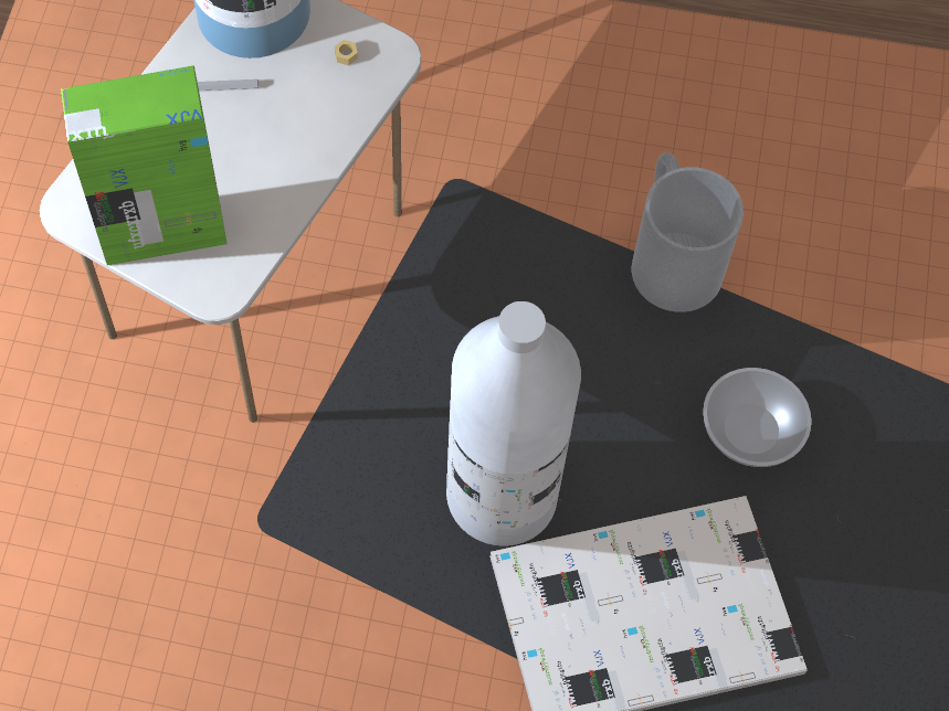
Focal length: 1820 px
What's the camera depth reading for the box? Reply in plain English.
Somewhere near 46.9 inches.
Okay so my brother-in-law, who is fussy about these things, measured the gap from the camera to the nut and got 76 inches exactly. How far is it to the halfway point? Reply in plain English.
That comes to 38 inches.
